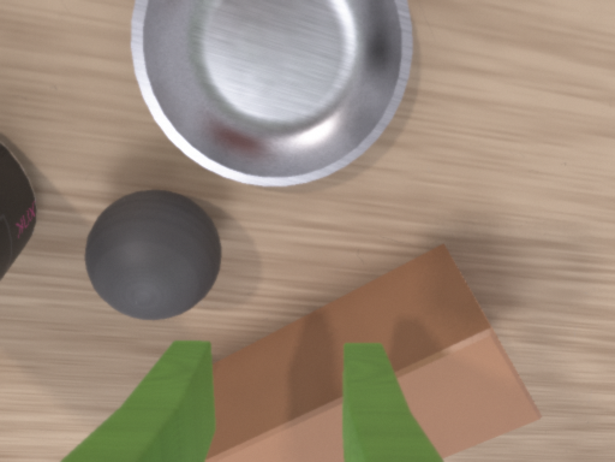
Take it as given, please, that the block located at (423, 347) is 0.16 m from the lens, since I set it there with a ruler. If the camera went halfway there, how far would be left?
0.08 m
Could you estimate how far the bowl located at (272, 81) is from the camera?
0.147 m
